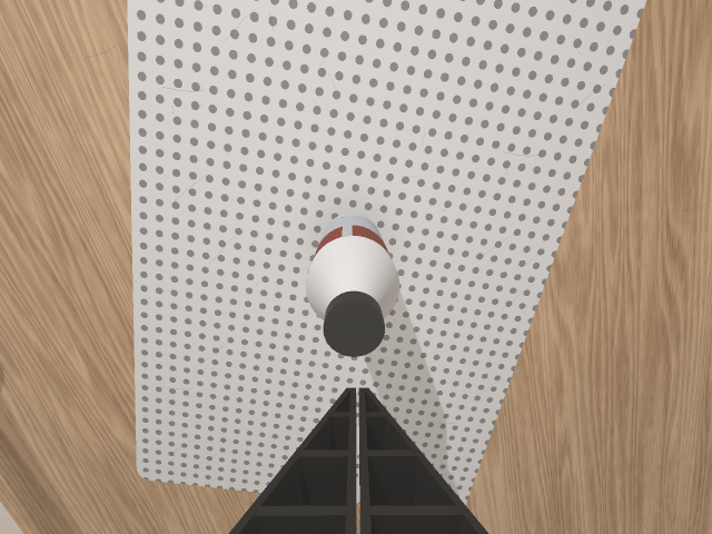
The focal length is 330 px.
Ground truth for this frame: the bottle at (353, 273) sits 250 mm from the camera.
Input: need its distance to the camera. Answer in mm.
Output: 250
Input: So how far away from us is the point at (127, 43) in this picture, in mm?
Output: 387
